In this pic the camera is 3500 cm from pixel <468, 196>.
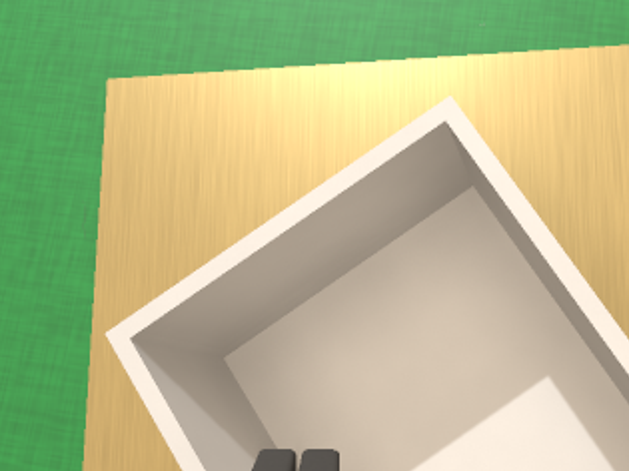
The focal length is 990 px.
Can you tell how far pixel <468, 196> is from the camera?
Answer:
3500 cm can't be right. It looks like about 39.4 cm.
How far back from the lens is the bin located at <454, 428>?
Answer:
37.8 cm
